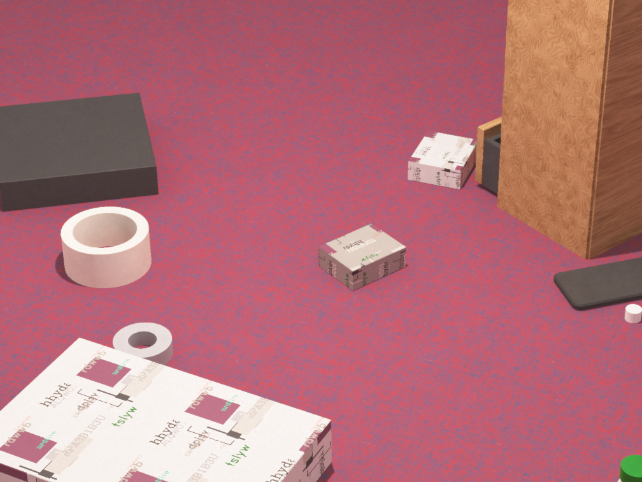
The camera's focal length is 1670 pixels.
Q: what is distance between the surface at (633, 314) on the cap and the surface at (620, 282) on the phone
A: About 0.07 m.
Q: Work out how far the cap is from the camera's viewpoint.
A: About 1.92 m.
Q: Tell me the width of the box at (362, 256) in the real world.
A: About 0.09 m.
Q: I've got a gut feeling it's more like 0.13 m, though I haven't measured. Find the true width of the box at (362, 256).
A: About 0.09 m.
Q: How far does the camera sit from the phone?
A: About 1.98 m.
